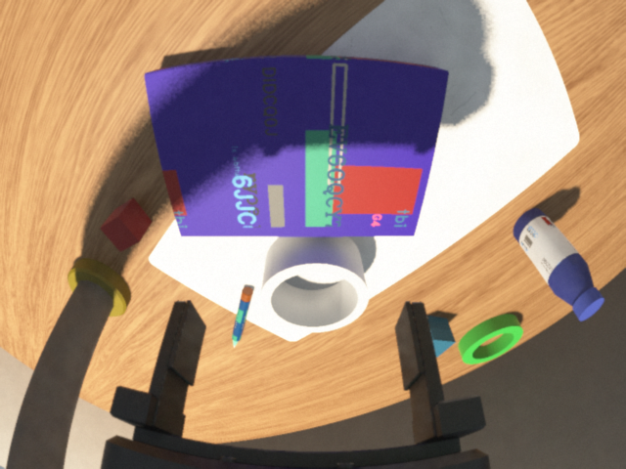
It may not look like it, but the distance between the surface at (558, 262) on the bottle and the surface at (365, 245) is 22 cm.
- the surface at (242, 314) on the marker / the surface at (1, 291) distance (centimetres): 62.2
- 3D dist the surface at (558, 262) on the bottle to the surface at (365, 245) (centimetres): 22
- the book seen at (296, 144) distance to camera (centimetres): 21.9
